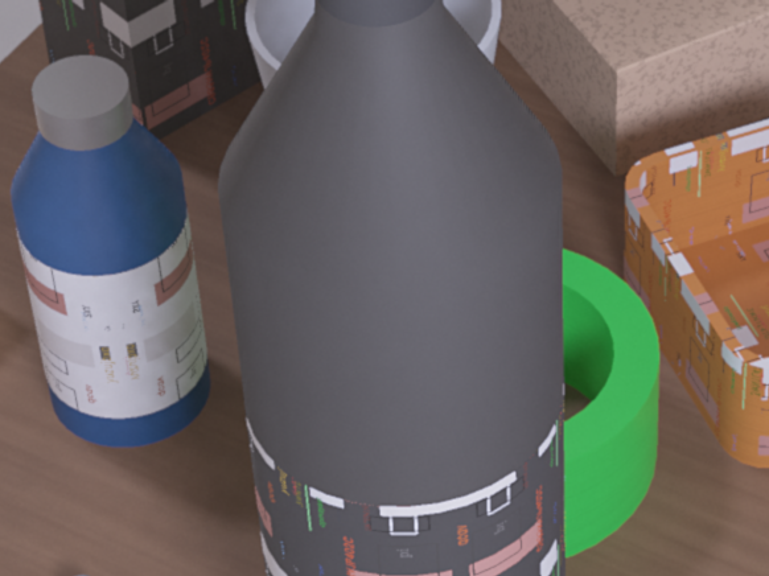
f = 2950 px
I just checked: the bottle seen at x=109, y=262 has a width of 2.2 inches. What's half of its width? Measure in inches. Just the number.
1.1
